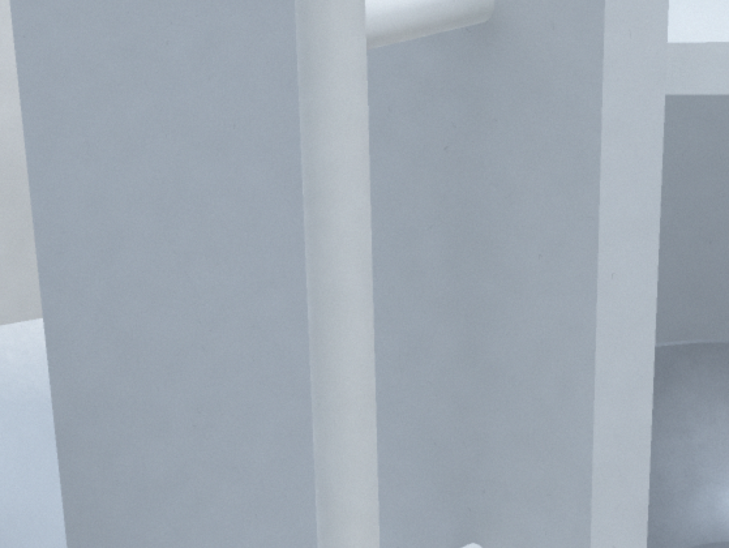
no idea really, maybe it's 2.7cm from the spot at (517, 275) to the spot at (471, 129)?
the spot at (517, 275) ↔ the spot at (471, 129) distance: 2.6cm
